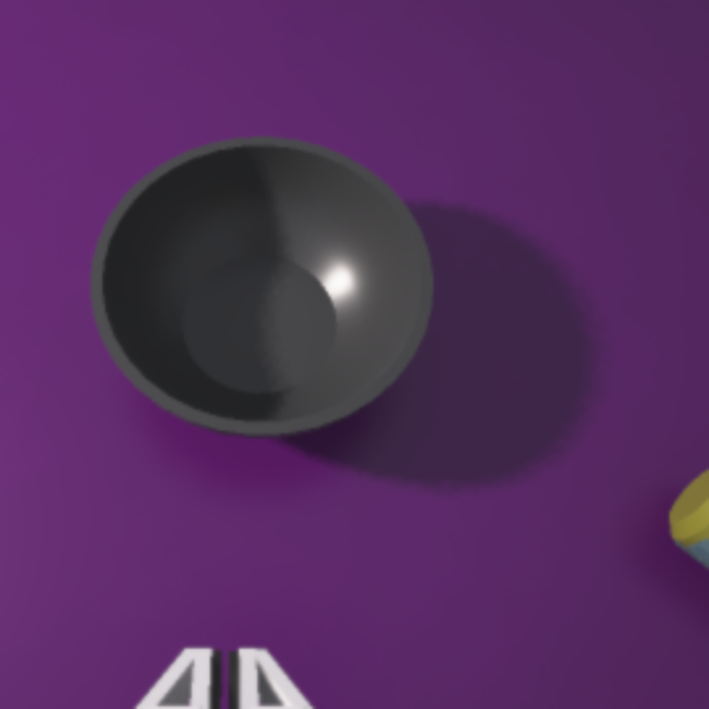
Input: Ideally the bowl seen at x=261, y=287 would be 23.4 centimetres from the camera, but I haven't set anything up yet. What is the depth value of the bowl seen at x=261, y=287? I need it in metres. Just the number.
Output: 0.201
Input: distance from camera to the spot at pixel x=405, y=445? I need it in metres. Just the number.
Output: 0.192
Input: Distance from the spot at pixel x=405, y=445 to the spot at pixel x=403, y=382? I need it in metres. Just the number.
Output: 0.018
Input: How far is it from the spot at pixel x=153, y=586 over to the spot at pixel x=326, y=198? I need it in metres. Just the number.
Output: 0.115
